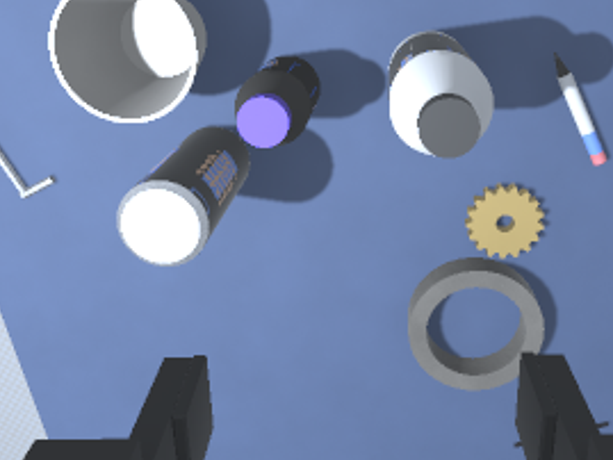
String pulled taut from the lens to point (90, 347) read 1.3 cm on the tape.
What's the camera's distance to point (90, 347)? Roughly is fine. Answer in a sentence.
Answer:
That 1.3 cm doesn't fit this picture. I'd estimate 60 cm.
